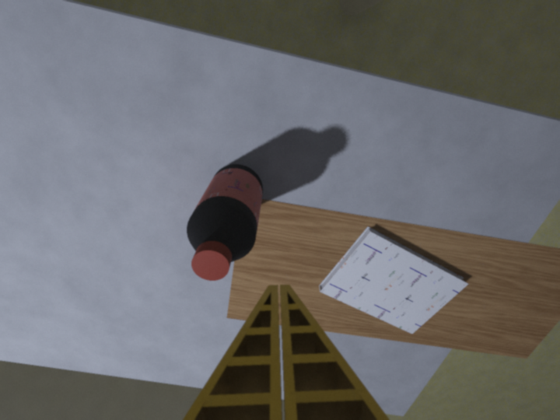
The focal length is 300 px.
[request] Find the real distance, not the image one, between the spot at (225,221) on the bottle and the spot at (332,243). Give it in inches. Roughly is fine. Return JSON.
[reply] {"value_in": 8}
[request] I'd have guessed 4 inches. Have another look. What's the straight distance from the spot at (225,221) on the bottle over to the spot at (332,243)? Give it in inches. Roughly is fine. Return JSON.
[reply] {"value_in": 8}
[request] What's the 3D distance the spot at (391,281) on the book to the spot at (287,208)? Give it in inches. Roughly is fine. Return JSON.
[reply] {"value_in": 7}
